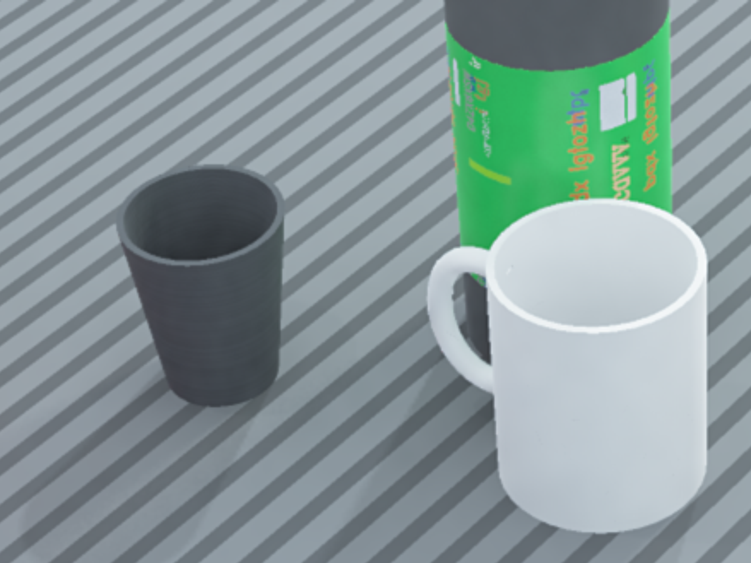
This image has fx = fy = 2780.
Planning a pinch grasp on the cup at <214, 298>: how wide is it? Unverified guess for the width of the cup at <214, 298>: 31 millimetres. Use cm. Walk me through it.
Depth ≈ 113.7 cm
Edges: (136, 285), (281, 285)
Apparent size = 281 - 136 = 145 px
Actual size = depth × apparent size / focal length = 113.7 × 145 / 2780 = 5.9 cm
